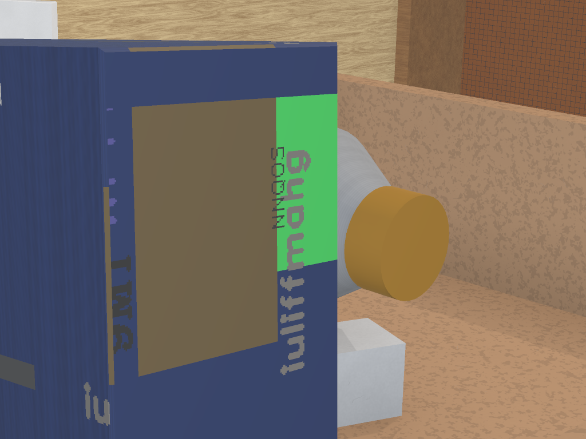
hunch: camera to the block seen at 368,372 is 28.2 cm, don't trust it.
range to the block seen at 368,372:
37.9 cm
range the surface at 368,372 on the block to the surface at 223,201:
16 cm
